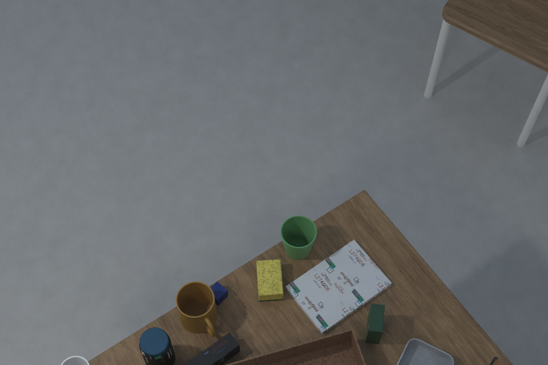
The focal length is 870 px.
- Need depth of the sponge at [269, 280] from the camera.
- around 204 centimeters
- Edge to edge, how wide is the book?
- around 14 centimeters
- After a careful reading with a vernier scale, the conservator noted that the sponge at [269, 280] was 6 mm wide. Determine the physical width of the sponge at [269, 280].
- That 6 mm doesn't fit this picture. I'd estimate 6 centimeters.
